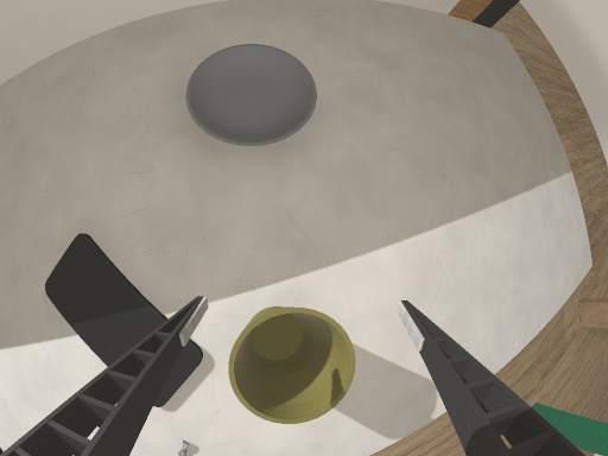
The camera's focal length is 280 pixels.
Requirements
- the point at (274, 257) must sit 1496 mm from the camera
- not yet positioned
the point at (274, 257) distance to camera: 229 mm
